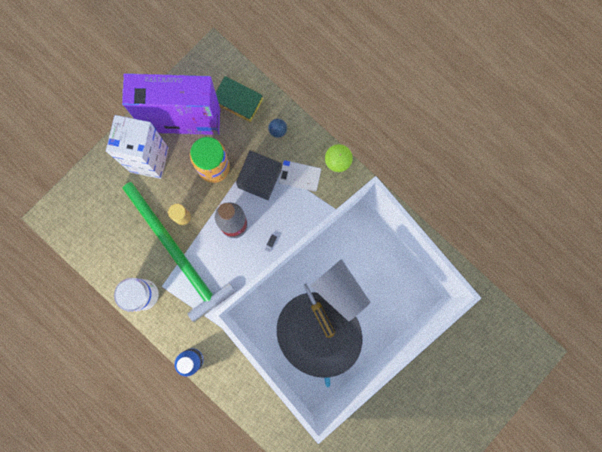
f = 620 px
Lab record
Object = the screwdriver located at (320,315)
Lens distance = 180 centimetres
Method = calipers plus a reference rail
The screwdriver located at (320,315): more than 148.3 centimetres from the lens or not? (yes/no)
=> Yes
